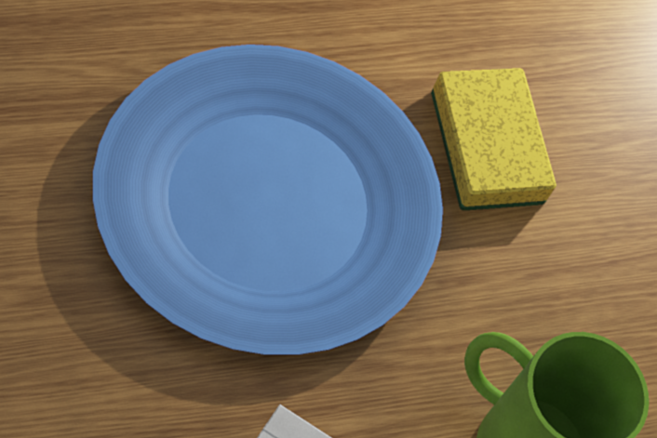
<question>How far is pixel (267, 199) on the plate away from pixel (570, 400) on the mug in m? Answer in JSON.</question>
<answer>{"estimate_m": 0.251}</answer>
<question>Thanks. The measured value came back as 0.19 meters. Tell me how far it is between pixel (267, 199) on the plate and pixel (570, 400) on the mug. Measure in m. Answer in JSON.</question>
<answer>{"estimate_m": 0.19}</answer>
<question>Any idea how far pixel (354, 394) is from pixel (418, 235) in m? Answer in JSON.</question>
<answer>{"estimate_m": 0.094}</answer>
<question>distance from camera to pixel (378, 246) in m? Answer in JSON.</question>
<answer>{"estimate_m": 0.77}</answer>
